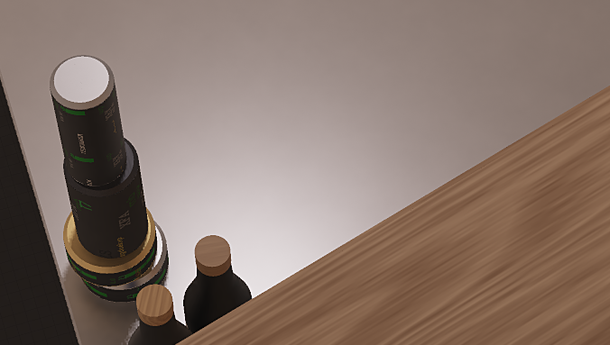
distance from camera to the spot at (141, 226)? 6.6 feet.
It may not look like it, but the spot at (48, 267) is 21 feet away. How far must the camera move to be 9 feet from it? 12 feet.
